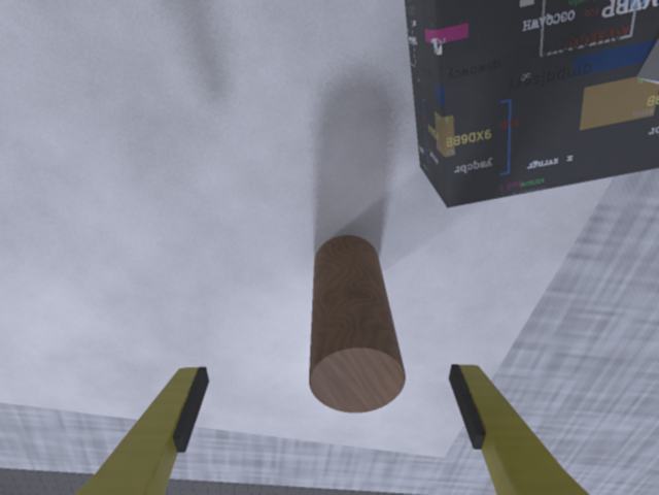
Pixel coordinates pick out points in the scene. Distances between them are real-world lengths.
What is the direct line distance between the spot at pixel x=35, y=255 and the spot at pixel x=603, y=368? approx 11.8 in
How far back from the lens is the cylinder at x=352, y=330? Close to 4.7 in.
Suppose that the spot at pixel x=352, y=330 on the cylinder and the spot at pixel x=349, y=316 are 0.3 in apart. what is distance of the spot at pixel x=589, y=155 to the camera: 4.9 in from the camera.
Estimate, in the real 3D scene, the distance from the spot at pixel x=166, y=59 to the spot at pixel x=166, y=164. I get 1.7 in.
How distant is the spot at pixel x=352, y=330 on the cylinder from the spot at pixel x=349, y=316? 0.3 in
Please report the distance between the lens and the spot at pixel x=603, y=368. Depth: 9.4 in.
